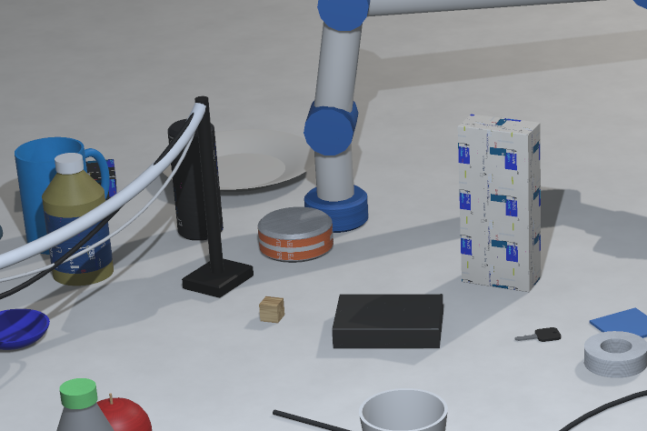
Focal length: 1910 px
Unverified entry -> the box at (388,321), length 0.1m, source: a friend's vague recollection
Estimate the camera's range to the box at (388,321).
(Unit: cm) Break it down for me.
True size ≈ 11.2 cm
Edge pixels: (333, 320), (442, 320)
Size in the image = 442 - 333 = 109 px
Distance from the camera = focal length * true size / size in the image = 1910 * 11.2 / 109 = 196.3 cm
